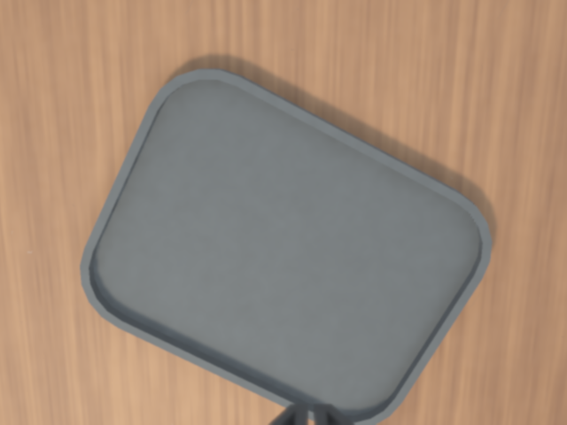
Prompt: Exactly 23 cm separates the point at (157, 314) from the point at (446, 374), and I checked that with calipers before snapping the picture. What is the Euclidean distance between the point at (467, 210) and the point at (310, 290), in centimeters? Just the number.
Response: 12.9

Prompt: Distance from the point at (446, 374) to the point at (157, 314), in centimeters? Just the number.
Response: 23

